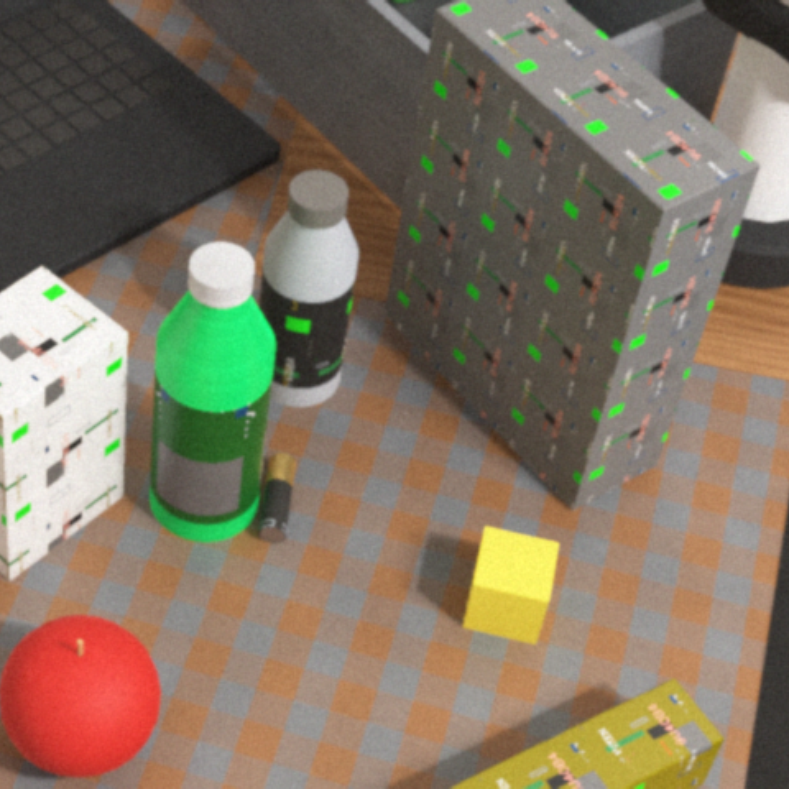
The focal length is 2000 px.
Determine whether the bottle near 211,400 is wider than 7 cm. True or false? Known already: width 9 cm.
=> true
